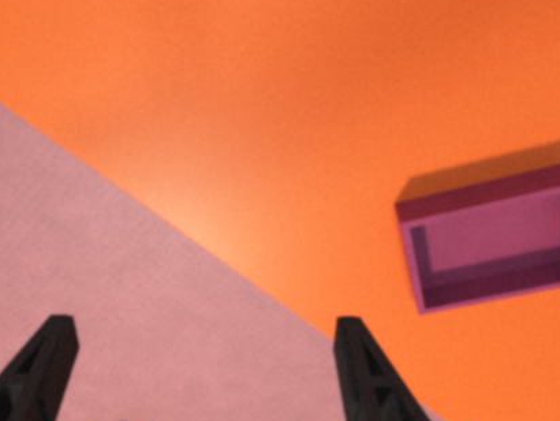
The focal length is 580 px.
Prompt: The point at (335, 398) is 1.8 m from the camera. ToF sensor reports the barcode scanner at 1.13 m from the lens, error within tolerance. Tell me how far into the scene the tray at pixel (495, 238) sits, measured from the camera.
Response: roughly 0.5 m

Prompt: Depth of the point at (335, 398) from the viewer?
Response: 1.8 m

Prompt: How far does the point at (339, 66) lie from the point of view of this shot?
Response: roughly 0.416 m

